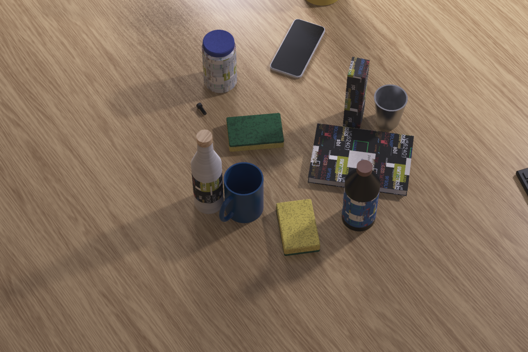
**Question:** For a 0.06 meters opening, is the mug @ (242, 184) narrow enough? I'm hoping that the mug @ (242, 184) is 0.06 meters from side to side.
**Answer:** No

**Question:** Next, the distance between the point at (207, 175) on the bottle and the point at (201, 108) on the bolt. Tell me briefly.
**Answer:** I get 0.29 meters.

